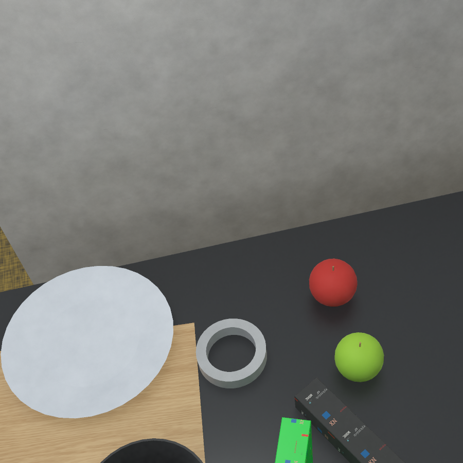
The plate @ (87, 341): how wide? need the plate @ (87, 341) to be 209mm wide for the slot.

266mm

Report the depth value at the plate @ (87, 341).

1187mm

